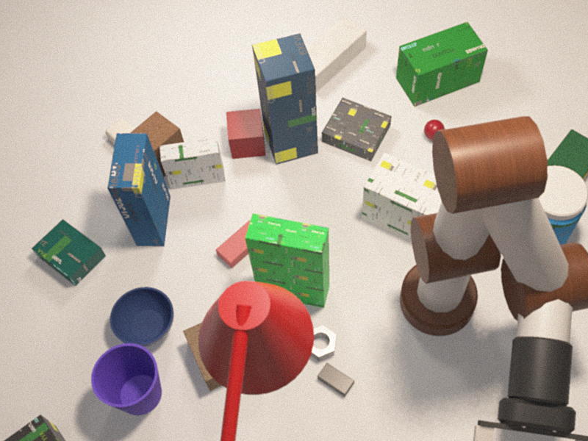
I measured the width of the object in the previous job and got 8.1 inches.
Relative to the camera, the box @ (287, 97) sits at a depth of 41 inches.
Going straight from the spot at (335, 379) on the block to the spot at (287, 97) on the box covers 15 inches.
